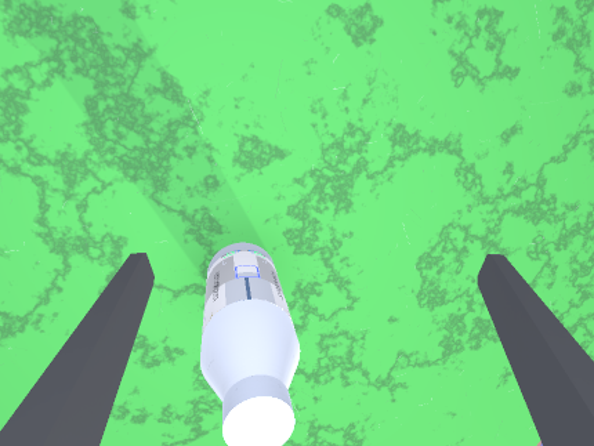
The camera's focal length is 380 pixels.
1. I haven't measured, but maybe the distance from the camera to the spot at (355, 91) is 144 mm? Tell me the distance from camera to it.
Around 272 mm.
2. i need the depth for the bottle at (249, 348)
Roughly 180 mm from the viewpoint.
